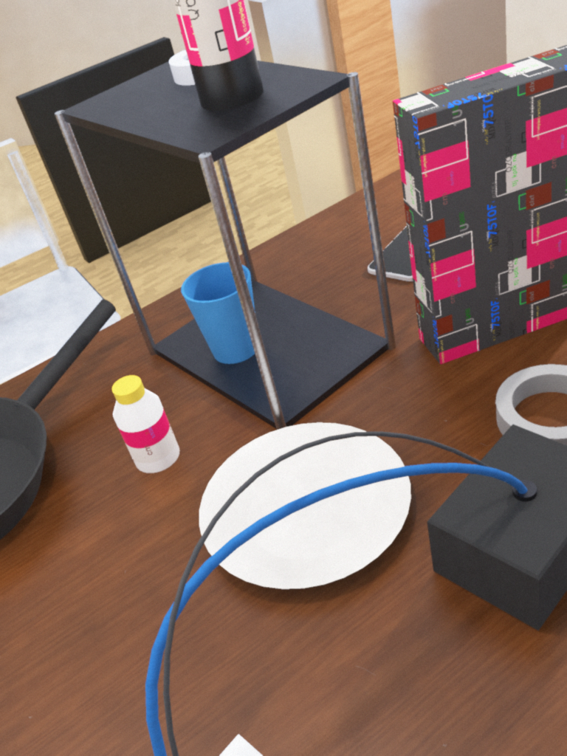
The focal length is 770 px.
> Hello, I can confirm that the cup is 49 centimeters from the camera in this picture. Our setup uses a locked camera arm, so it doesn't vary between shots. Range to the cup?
Based on your figure, 49 centimeters.
